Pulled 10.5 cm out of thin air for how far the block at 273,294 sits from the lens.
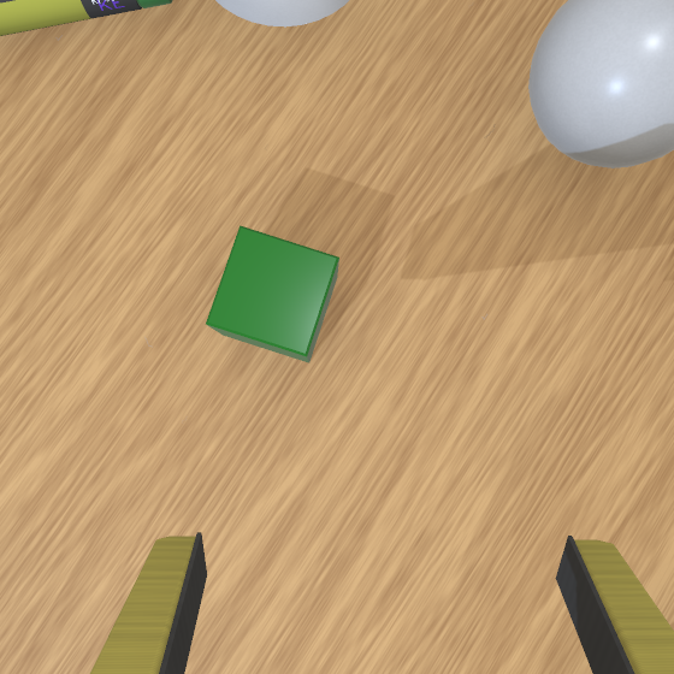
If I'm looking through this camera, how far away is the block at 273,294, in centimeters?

Its depth is about 16.8 cm.

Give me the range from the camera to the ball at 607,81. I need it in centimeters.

Approximately 15.9 cm.

